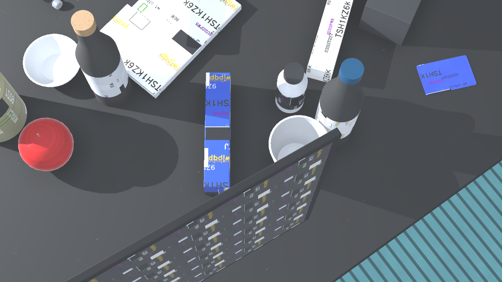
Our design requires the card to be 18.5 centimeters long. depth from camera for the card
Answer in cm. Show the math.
Physical size ≈ 8.5 cm
Edge pixels: (421, 80), (471, 69)
Size in pixels = sqrt((471 - 421)^2 + (80 - 69)^2) = 51 px
Focal length ≈ 710 px
Depth = focal length * physical size / size in pixels = 710 * 8.5 / 51 = 118.3 cm
